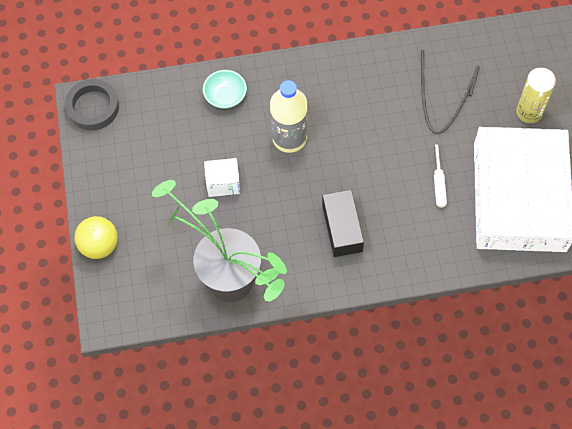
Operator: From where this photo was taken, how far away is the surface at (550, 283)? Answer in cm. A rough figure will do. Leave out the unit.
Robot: 282
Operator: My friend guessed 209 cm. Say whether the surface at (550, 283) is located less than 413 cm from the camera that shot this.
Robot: yes
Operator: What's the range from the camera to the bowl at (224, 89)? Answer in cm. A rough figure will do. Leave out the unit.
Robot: 225
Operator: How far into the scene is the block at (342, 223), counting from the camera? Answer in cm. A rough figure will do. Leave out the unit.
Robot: 208
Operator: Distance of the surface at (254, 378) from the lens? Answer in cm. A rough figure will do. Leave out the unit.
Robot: 273
